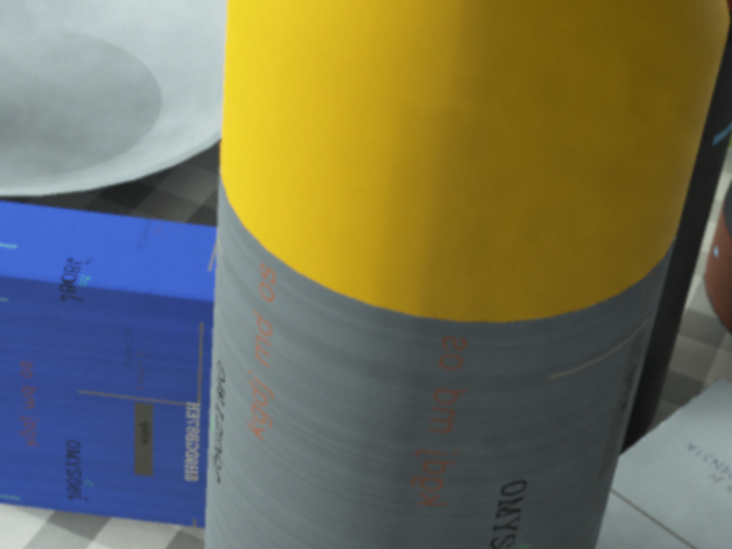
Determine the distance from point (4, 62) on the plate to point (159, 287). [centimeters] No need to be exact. 22cm.
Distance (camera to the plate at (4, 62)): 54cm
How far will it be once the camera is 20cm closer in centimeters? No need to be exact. 34cm.
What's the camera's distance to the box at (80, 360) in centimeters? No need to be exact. 36cm.
